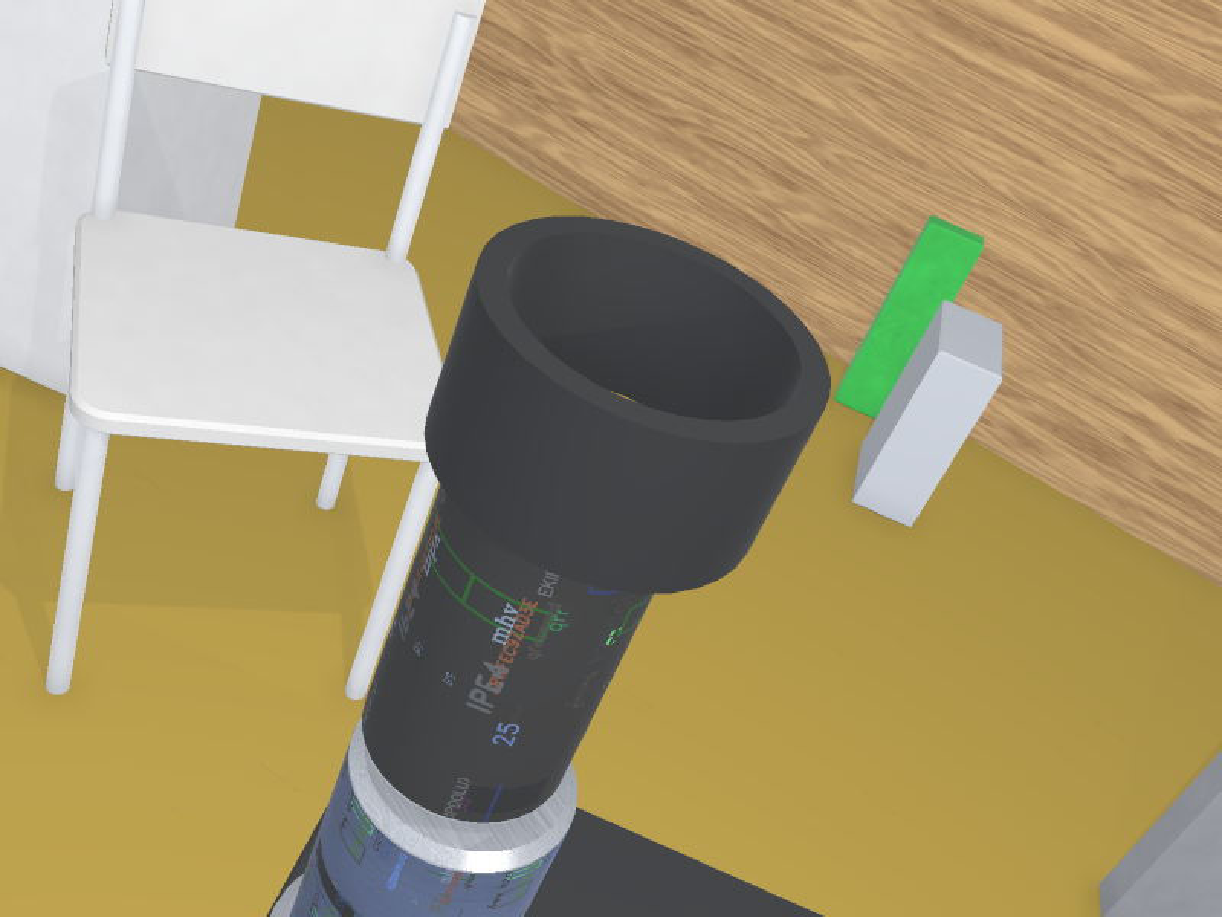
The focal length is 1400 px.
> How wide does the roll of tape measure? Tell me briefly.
The width across the roll of tape works out to 86mm.
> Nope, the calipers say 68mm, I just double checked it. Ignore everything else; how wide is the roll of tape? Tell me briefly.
Width-wise, the roll of tape comes in at 68mm.
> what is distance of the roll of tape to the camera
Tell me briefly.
The distance between the lens and the roll of tape is 244mm.
